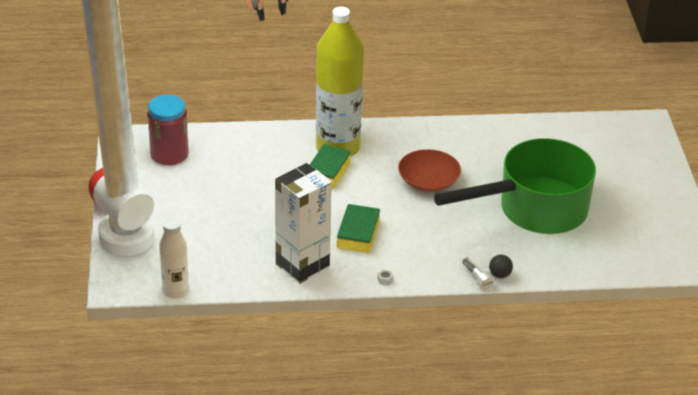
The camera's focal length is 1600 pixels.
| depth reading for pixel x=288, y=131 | 3.2 m. |
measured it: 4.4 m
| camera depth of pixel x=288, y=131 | 4.4 m. |
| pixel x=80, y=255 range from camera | 5.8 m. |
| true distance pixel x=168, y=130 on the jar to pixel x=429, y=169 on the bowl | 0.7 m. |
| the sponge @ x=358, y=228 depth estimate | 4 m. |
